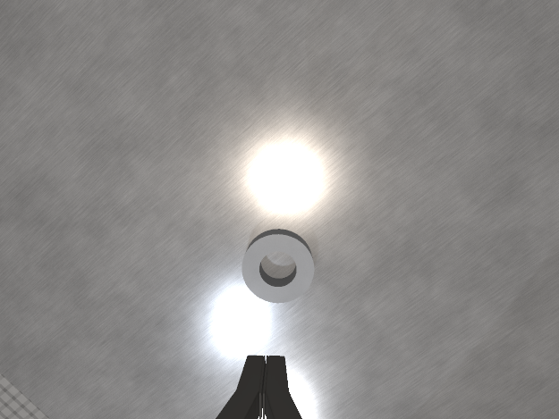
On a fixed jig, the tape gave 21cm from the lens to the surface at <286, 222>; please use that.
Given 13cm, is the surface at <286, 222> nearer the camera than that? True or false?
False
